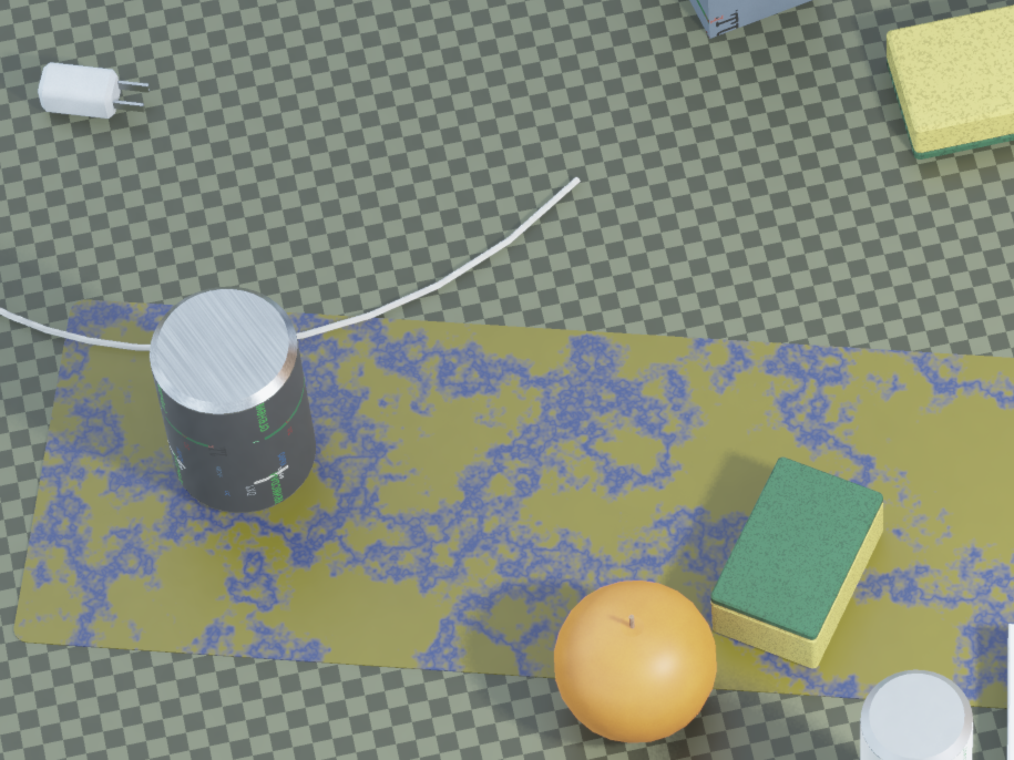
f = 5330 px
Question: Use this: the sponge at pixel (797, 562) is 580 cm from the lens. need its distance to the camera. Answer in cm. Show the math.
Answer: Distance from the camera ≈ 580.0 cm (as stated)
Answer: 580.0 cm
